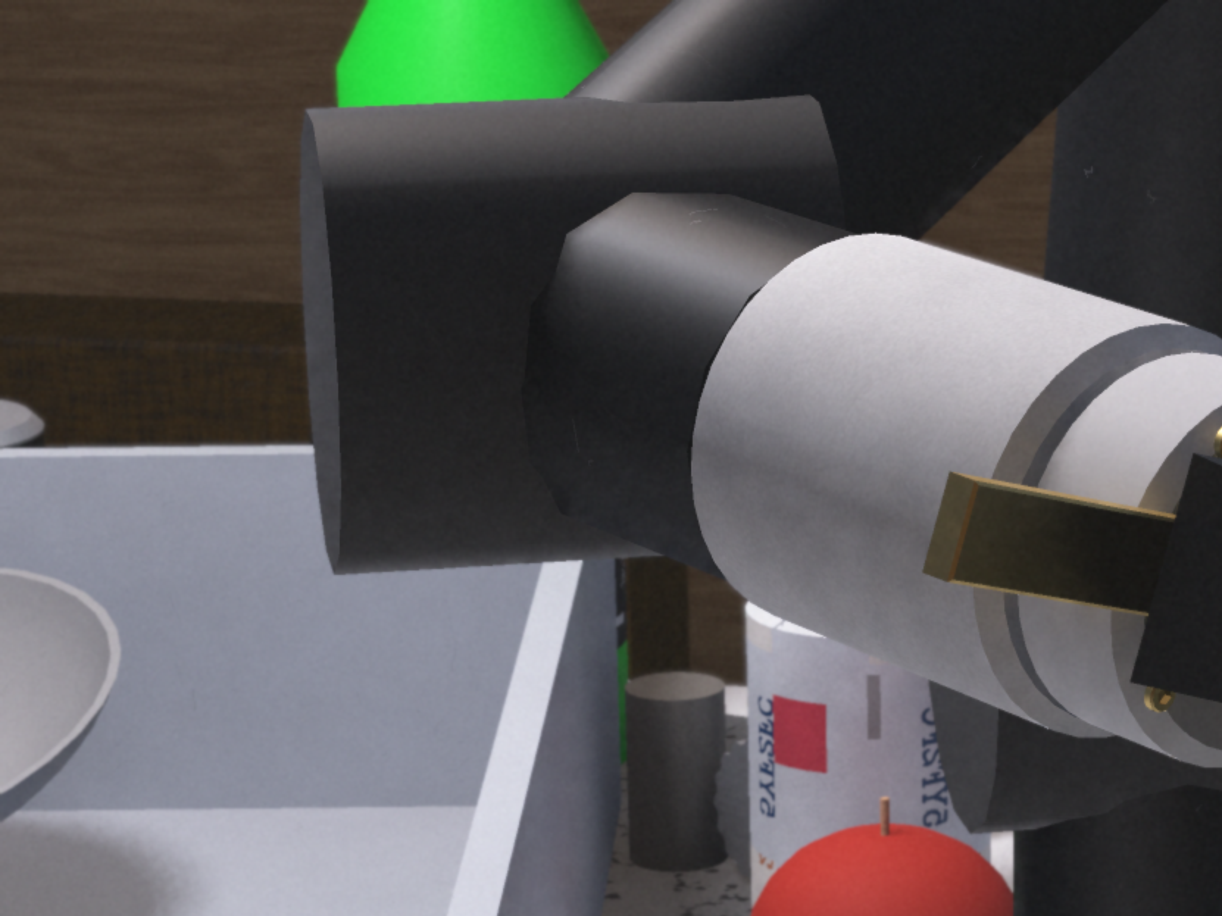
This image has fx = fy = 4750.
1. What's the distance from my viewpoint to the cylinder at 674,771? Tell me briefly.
Roughly 1.46m.
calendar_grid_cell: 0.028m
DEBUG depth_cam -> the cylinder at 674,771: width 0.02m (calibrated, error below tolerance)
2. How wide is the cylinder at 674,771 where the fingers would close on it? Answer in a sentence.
No need to estimate: it's 0.02m.
